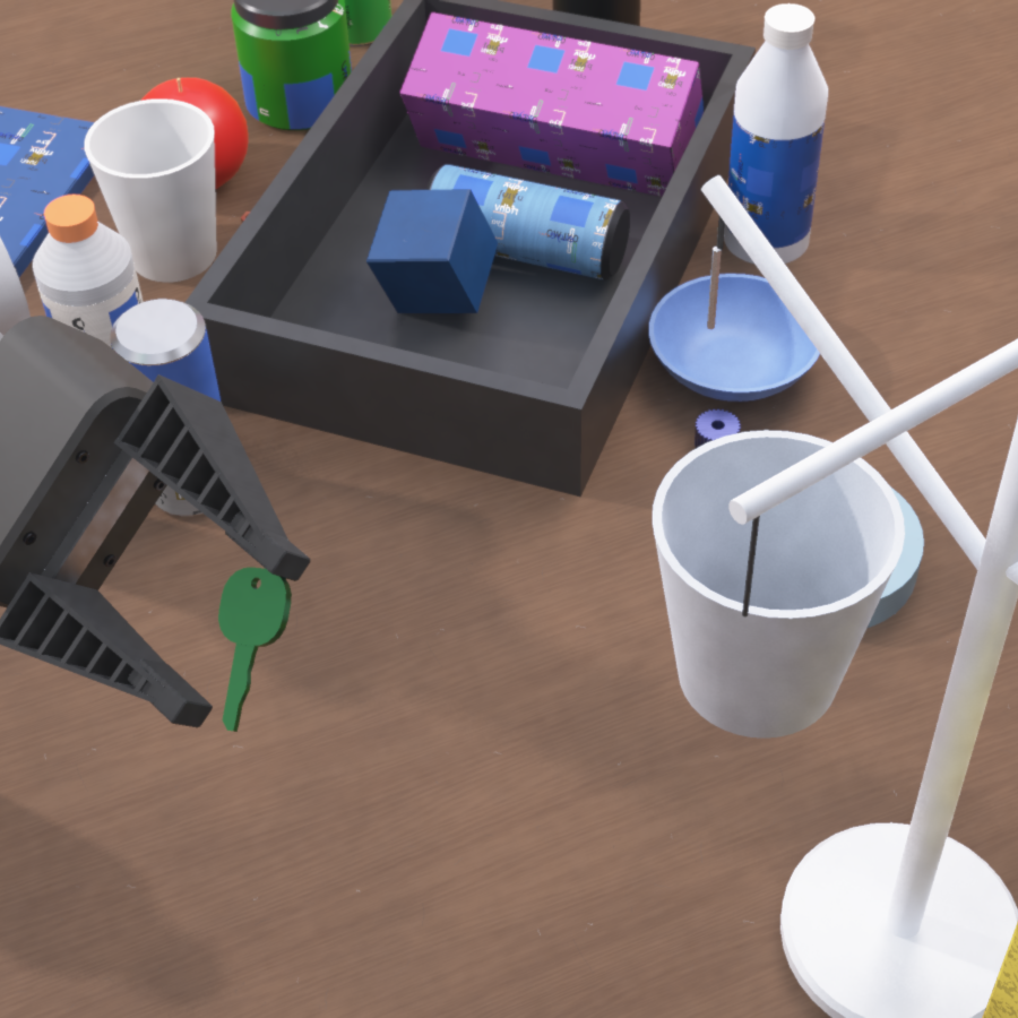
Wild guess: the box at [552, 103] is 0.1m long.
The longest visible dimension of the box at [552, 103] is 0.2m.
